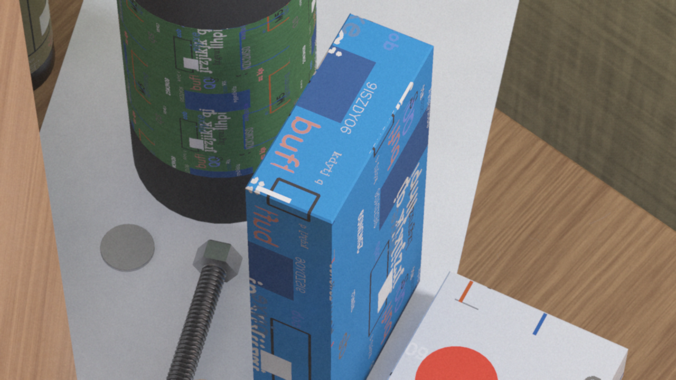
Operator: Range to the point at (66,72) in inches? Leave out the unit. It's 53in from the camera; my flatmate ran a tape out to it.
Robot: 53
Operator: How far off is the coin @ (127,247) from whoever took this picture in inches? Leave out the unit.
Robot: 50.8
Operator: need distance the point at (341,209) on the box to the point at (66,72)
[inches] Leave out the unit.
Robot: 11.8
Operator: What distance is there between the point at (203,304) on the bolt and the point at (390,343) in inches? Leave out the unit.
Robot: 3.4
